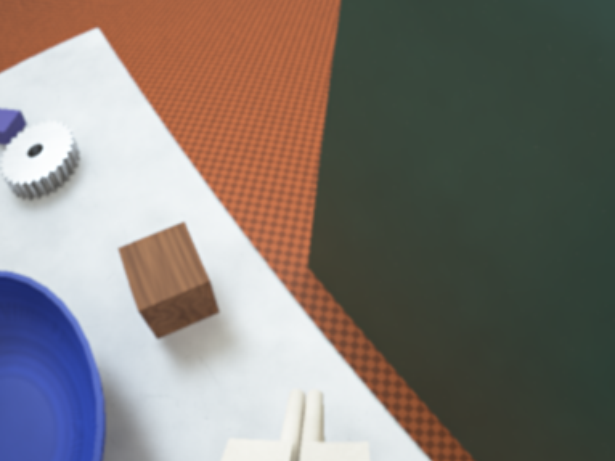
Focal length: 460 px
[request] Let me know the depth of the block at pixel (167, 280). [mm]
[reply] 201 millimeters
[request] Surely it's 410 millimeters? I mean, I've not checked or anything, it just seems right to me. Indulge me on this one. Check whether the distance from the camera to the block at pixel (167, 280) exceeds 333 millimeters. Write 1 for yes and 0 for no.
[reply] 0
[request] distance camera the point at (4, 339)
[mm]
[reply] 203 millimeters
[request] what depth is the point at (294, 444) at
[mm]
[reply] 99 millimeters
